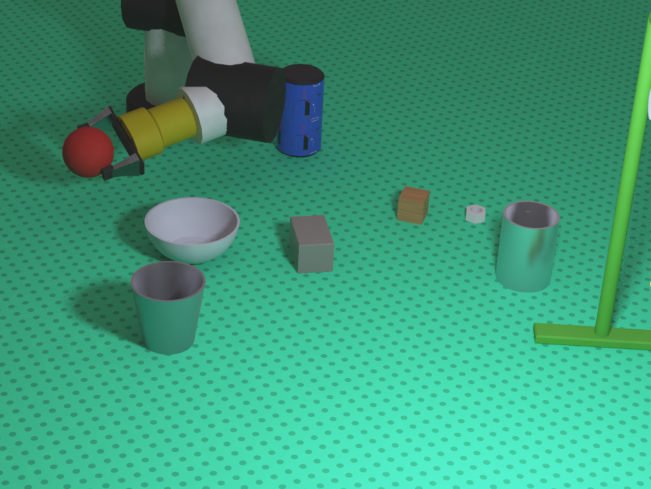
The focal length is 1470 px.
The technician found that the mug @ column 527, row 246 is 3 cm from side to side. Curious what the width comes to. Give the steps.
Real size = 3.0 cm (as stated)
Answer: 3.0 cm
